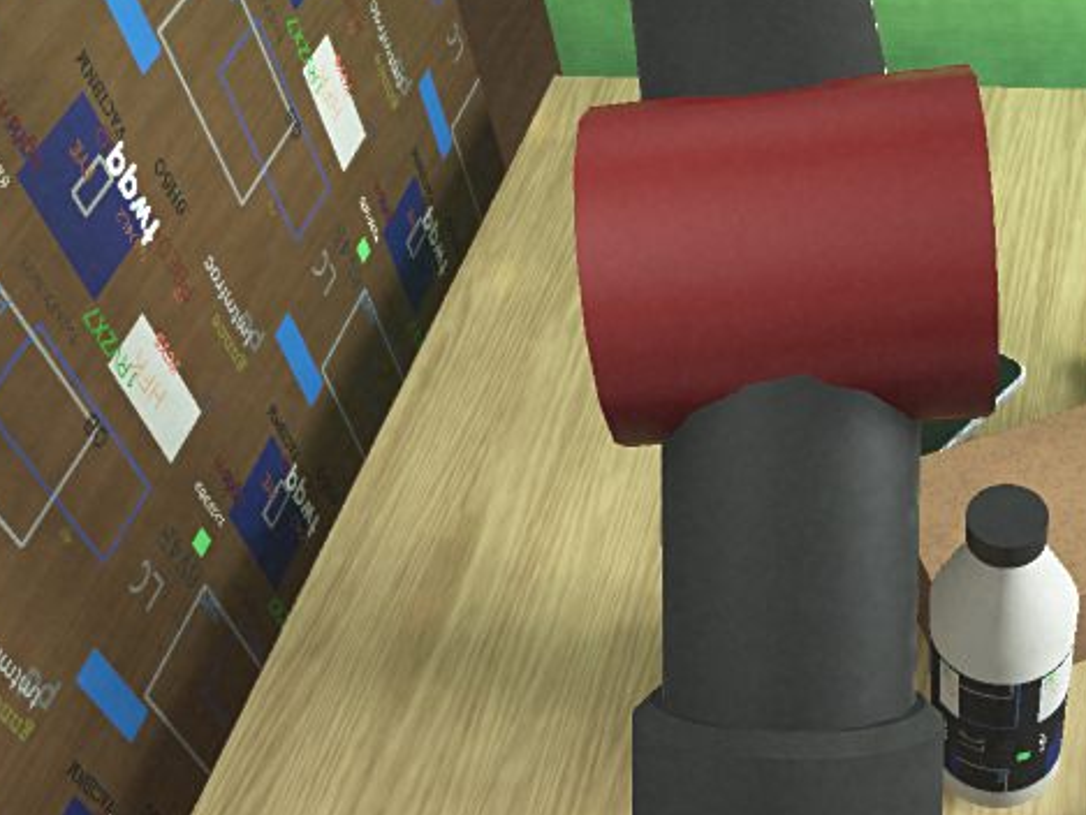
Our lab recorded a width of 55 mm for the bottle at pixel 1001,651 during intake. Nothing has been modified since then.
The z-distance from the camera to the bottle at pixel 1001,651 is 559 mm.
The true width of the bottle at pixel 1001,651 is 55 mm.
